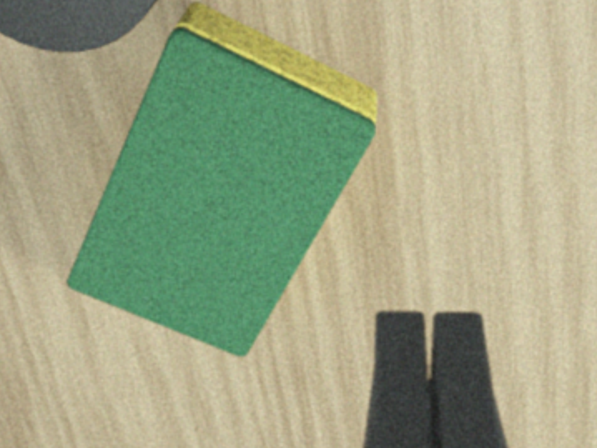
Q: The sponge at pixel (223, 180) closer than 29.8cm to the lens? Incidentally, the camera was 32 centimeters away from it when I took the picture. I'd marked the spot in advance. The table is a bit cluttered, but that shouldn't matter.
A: No
